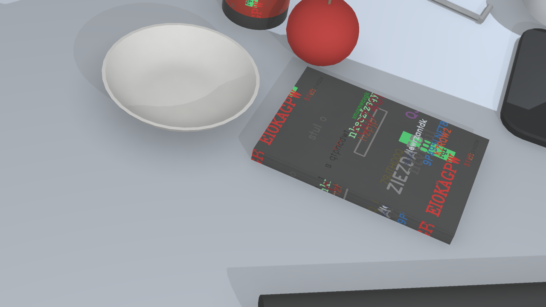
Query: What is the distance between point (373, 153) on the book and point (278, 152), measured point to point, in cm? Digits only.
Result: 8.3
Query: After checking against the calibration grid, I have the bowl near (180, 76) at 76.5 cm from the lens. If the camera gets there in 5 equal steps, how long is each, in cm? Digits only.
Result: 15.3
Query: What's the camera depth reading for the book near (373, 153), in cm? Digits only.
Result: 72.3
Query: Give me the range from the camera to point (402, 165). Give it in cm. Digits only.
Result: 71.9
